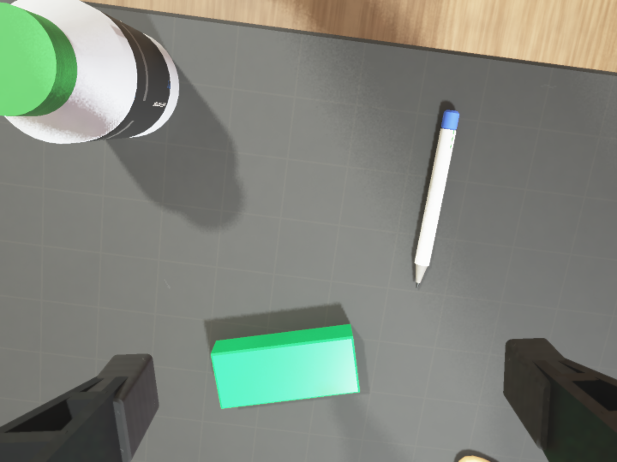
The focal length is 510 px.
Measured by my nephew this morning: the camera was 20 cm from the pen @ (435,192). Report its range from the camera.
Using the given value, 20 cm.
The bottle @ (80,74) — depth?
That's 13 cm.
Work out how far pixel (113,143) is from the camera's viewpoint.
The camera is 20.2 cm from pixel (113,143).
